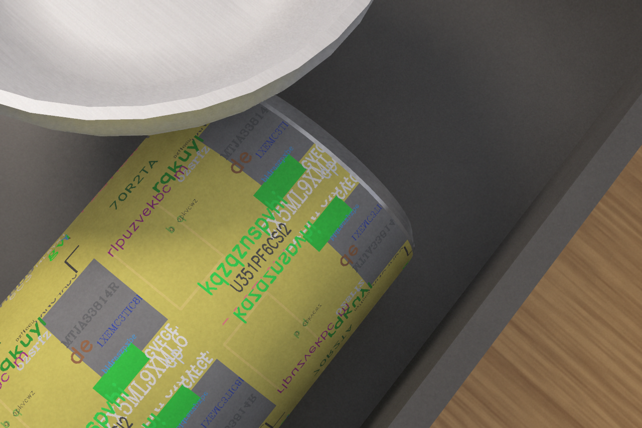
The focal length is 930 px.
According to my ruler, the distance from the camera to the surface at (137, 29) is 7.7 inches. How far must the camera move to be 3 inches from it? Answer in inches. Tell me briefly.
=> That comes to 4.7 inches.
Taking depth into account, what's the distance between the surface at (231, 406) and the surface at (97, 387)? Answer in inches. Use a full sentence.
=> The direct distance between the surface at (231, 406) and the surface at (97, 387) works out to 1 inch.
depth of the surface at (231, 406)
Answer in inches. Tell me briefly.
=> The surface at (231, 406) is at a depth of 7 inches.
